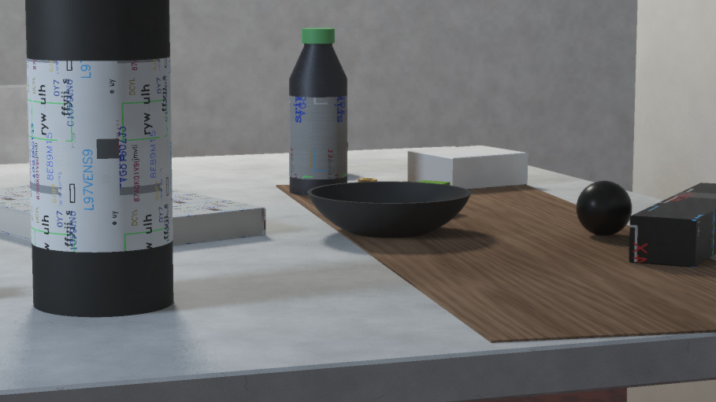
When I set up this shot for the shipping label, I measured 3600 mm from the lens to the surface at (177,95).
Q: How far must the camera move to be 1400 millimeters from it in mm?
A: 2200 millimeters.
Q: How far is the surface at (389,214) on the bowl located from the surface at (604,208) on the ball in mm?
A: 131 millimeters.
